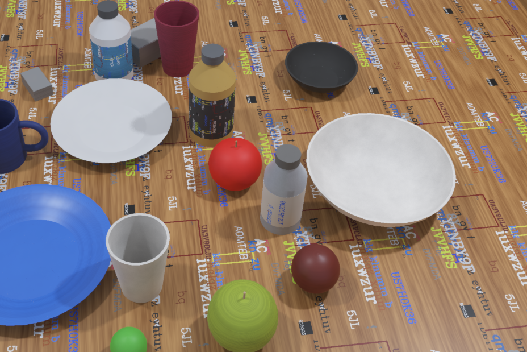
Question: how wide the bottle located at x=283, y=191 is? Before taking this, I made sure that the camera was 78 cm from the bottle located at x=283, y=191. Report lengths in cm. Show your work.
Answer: Depth = 78.0 cm (from the question)
Edge pixels: (263, 187), (305, 191)
Apparent size = √((305 − 263)² + (191 − 187)²) = 42 px
Focal length ≈ 730 px
Real size = depth × apparent size ÷ focal length = 78.0 × 42 ÷ 730 = 4.5 cm
